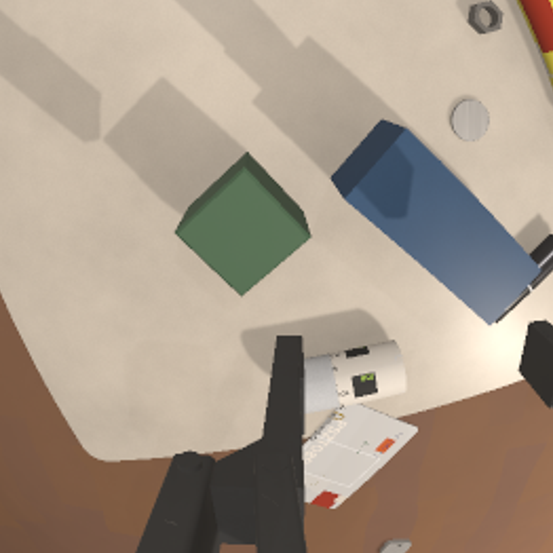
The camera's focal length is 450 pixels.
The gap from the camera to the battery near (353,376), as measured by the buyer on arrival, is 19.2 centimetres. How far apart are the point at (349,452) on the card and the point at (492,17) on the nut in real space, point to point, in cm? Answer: It comes to 23.5 centimetres.
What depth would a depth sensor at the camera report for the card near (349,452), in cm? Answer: The camera is 24.4 centimetres from the card near (349,452).
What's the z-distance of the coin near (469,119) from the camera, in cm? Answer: Depth: 16.6 centimetres.
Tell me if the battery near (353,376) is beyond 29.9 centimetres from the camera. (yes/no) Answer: No
